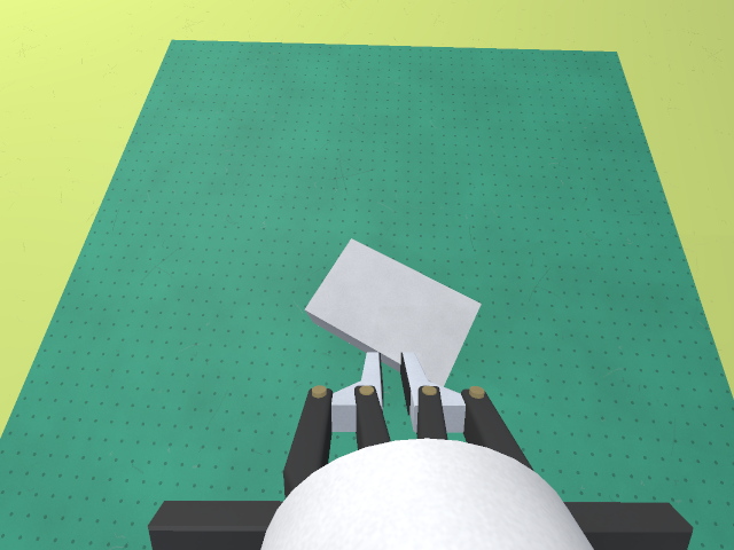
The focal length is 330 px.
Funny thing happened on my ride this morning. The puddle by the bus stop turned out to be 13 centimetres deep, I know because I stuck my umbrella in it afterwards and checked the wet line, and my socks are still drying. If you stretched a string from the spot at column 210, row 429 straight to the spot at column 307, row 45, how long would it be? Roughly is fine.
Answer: Straight line: 35 centimetres.
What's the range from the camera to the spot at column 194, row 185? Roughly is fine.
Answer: I'd estimate 26 centimetres.
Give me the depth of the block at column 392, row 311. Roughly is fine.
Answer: The depth is 19 centimetres.
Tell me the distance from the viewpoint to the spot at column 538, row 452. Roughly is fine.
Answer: The depth is 19 centimetres.
